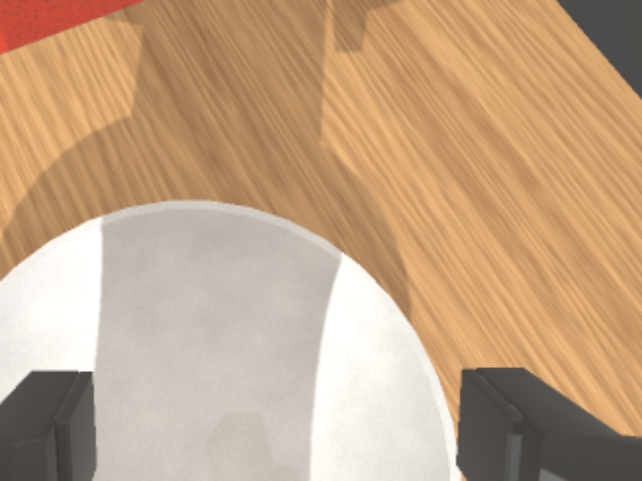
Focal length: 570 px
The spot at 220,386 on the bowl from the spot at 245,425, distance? 15 millimetres
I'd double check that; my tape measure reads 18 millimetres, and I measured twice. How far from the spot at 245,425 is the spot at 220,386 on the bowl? 18 millimetres
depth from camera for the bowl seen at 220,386 231 millimetres
